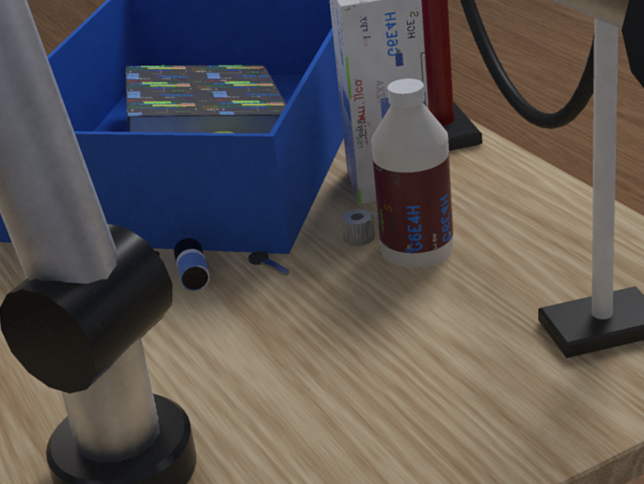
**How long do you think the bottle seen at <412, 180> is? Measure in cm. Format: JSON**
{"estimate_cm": 16.6}

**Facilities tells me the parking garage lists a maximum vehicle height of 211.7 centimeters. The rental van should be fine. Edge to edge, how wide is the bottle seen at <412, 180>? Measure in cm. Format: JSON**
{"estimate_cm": 6.5}

